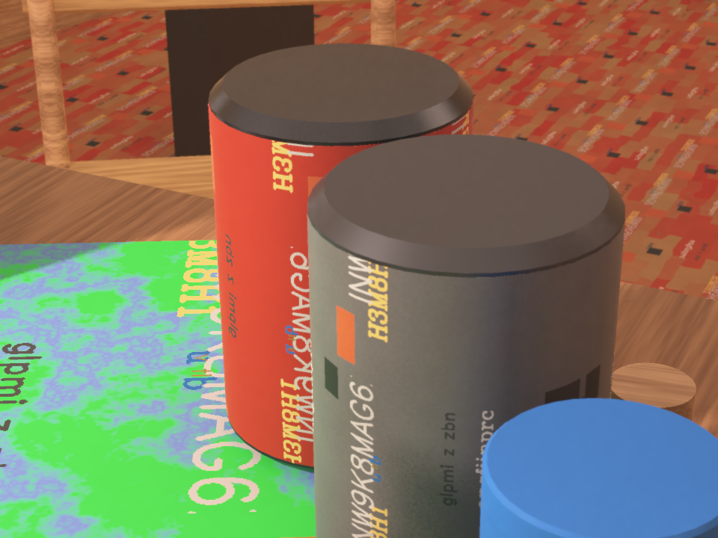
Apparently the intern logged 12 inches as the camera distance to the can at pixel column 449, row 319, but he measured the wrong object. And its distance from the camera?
approx. 12.3 inches
